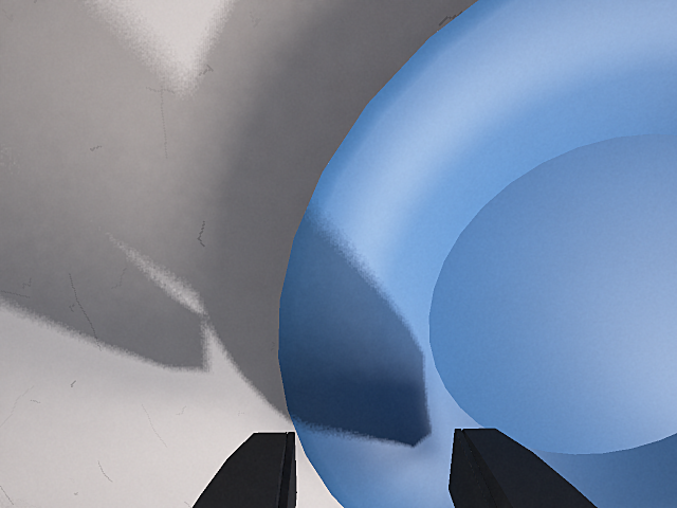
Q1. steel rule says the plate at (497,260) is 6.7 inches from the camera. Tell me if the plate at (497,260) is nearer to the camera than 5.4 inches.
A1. no

